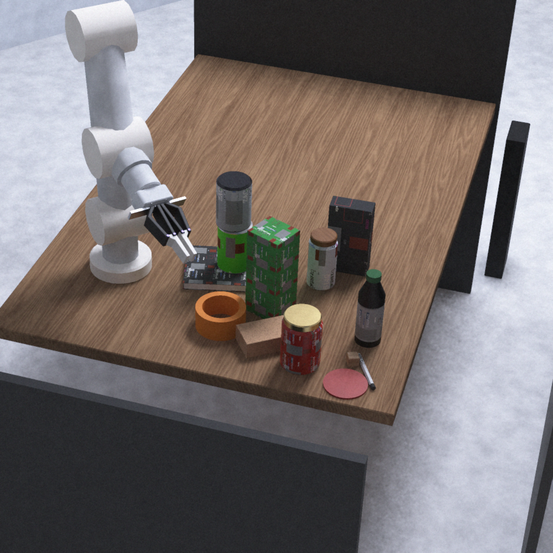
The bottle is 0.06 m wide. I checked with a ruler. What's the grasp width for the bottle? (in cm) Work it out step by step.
True size ~ 6.0 cm (given)
There's nothing to calculate: the width is 6.0 cm.
